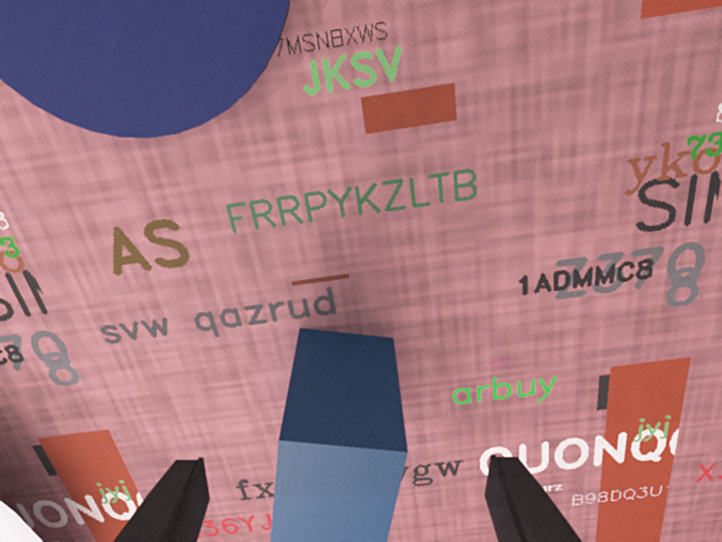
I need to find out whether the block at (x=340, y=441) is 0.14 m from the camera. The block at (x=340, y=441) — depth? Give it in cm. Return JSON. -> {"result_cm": 13}
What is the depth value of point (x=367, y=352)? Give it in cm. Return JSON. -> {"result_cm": 16.8}
